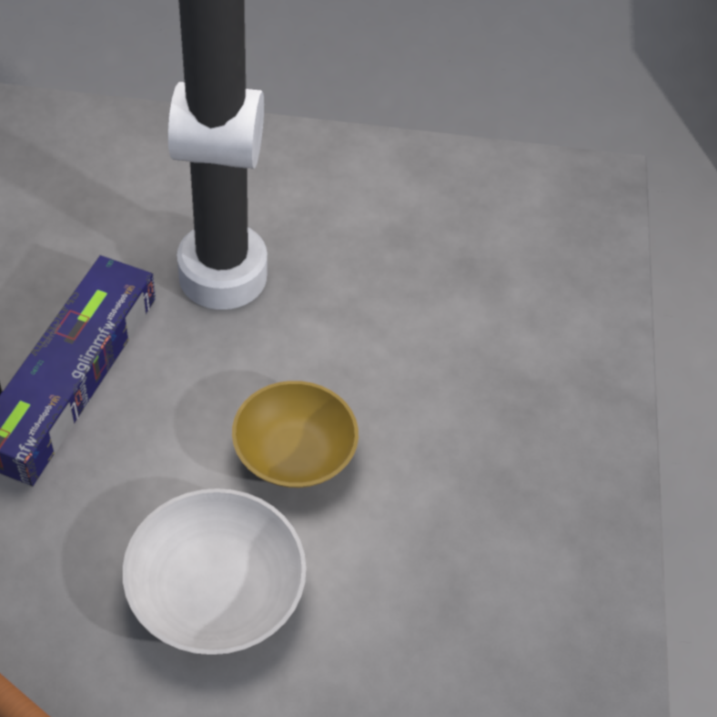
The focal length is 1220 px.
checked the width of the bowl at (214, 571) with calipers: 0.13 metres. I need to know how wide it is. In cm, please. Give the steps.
True size = 13.0 cm (from the question)
No estimate is needed, so the answer is 13.0 cm.
